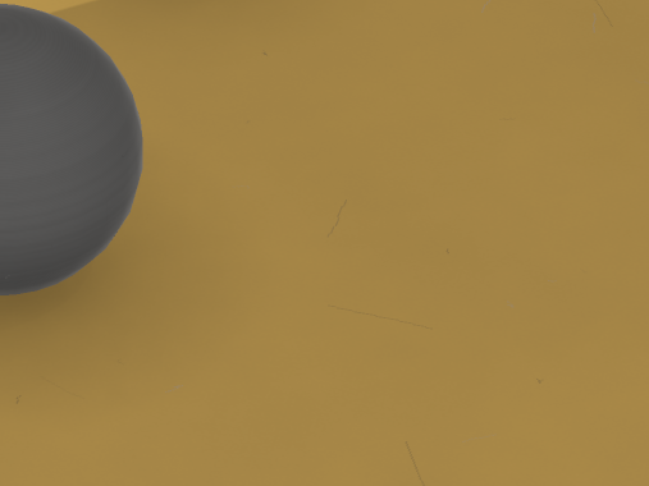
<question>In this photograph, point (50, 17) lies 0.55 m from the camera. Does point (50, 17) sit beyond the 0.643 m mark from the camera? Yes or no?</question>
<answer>no</answer>
